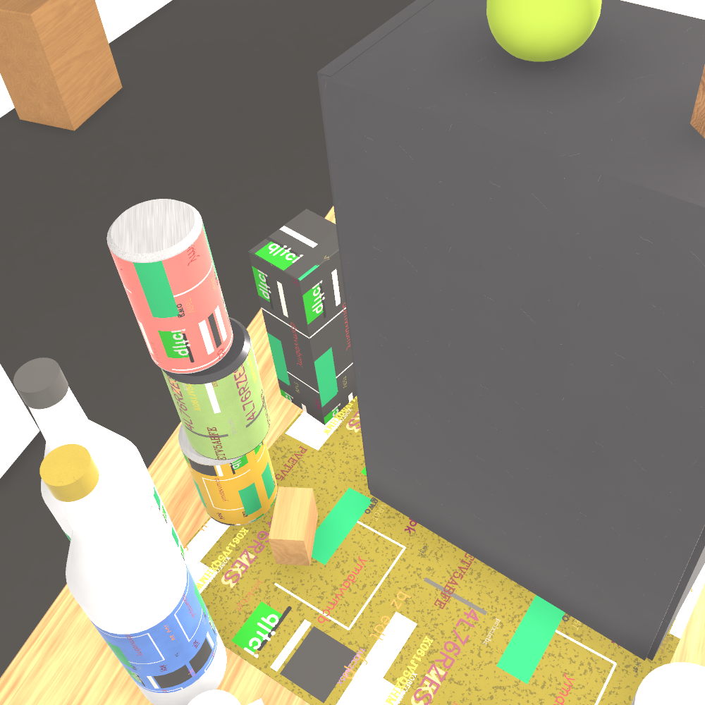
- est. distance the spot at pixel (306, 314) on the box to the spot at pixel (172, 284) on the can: 20.1 cm
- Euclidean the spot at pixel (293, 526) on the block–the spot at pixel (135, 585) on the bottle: 21.6 cm
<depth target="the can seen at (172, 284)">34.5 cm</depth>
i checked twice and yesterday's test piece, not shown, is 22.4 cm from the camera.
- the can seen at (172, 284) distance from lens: 34.5 cm
